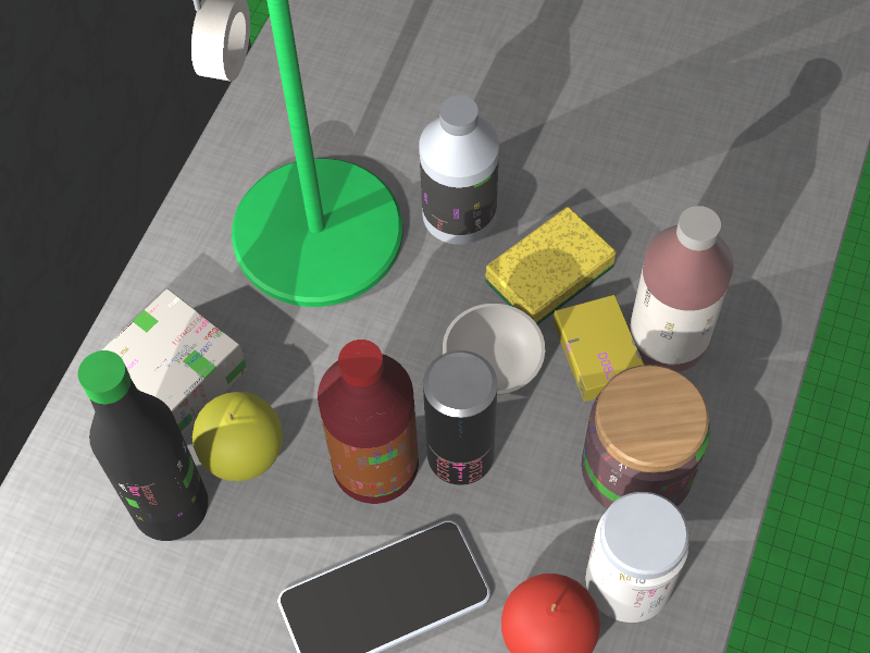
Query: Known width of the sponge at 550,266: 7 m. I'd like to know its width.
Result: That 7 m doesn't fit this picture. I'd estimate 7 cm.
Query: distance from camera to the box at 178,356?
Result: 108 cm
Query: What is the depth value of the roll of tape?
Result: 78 cm
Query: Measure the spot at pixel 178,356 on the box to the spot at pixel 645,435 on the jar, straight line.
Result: 37 cm
